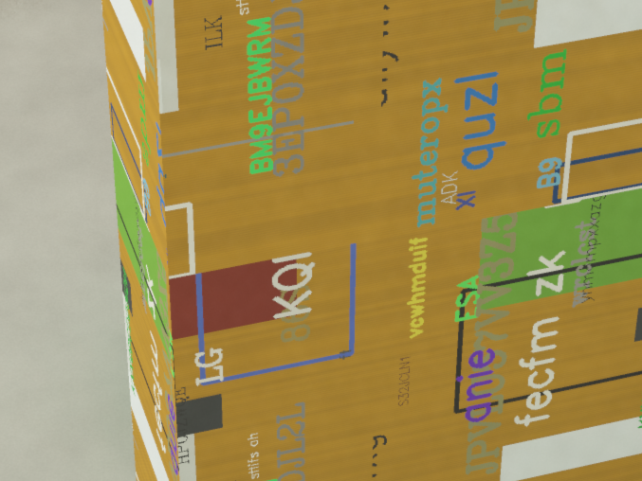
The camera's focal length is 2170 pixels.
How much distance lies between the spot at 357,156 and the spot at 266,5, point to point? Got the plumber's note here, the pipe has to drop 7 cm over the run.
About 5 cm.

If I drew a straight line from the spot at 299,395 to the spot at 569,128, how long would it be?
About 9 cm.

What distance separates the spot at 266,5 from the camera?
About 44 cm.

